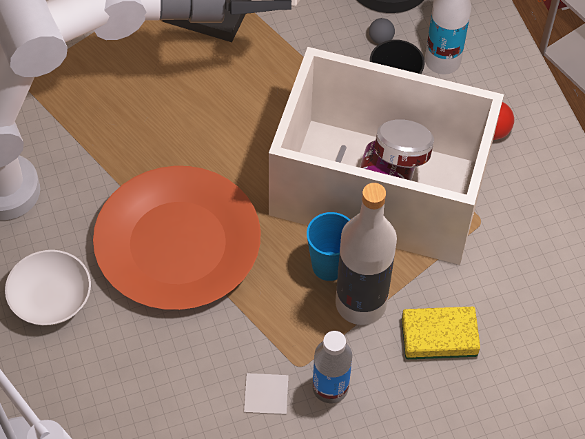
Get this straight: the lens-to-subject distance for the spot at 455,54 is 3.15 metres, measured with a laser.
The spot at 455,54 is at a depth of 3.15 metres.
